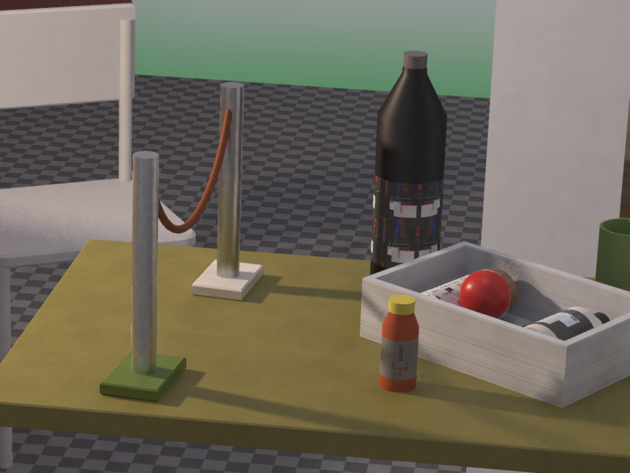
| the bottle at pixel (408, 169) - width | 0.3ft. |
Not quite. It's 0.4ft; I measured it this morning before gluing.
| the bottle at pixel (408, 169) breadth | 0.4ft. |
